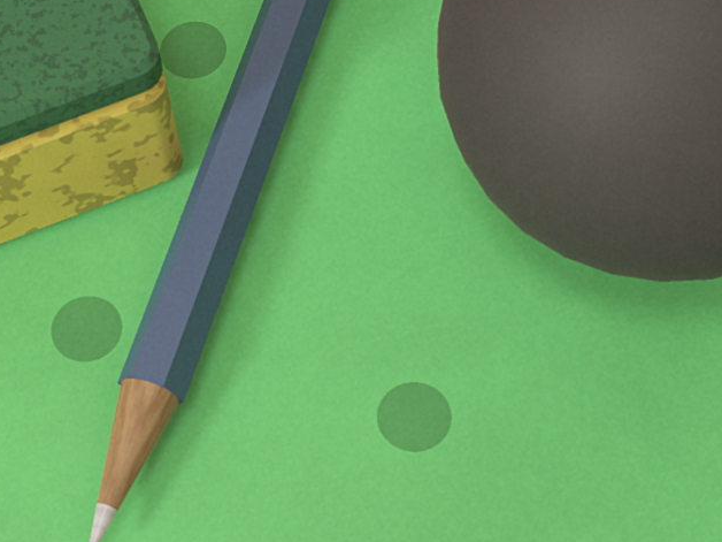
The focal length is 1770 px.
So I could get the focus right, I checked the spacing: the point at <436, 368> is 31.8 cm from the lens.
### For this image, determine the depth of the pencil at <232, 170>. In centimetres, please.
About 32.3 cm.

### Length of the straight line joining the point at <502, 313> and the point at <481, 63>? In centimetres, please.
About 5.9 cm.

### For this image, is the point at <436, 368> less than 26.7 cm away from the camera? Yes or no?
No.

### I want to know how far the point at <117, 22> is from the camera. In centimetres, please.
About 30.1 cm.

